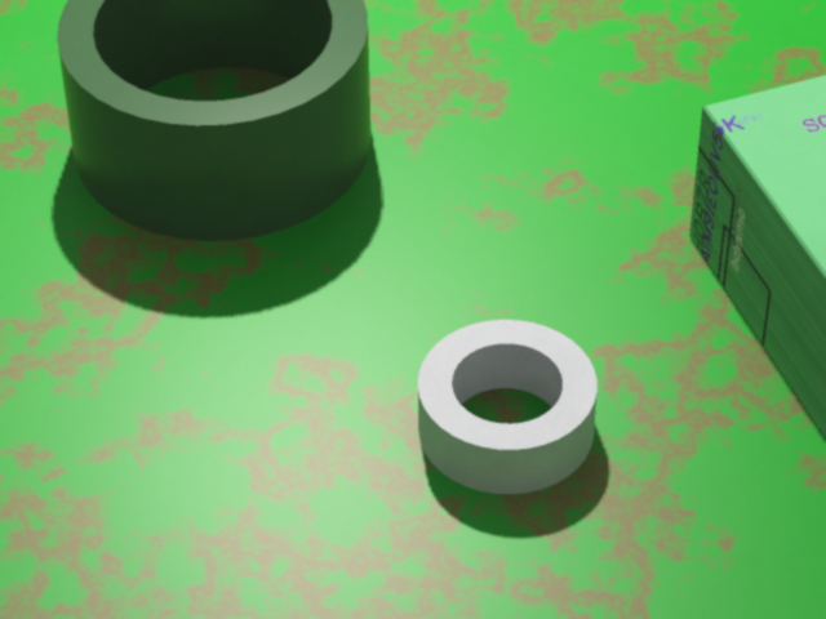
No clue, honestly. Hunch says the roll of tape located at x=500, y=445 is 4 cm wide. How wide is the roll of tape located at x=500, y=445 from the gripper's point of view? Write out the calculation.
Distance: about 68.4 cm
Endpoints: (418, 406), (595, 406)
Size in pixels = 595 - 418 = 177 px
Focal length: about 2400 px
Physical size = distance * size in pixels / focal length = 68.4 * 177 / 2400 = 5.0 cm
